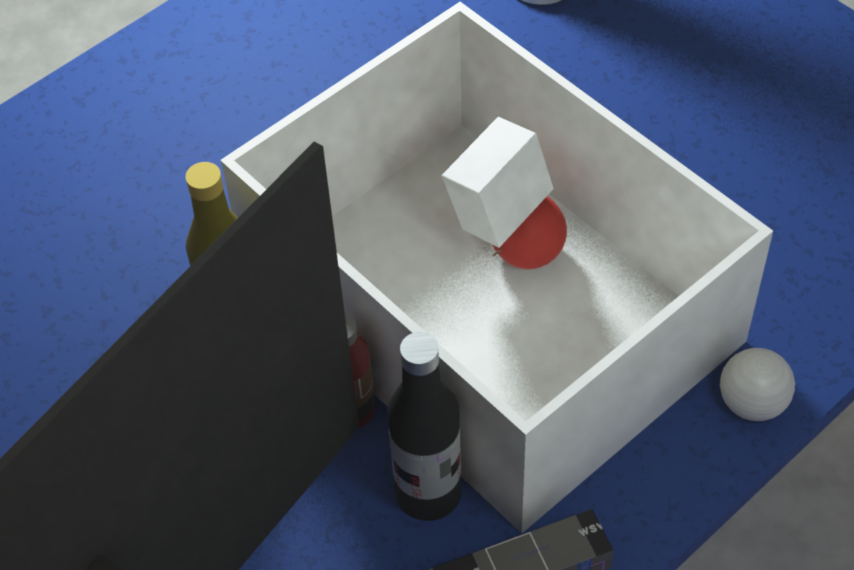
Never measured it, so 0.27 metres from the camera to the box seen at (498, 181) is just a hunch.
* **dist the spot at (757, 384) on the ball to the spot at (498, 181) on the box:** 0.3 metres.
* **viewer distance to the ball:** 1.36 metres.
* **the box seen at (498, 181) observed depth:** 1.4 metres.
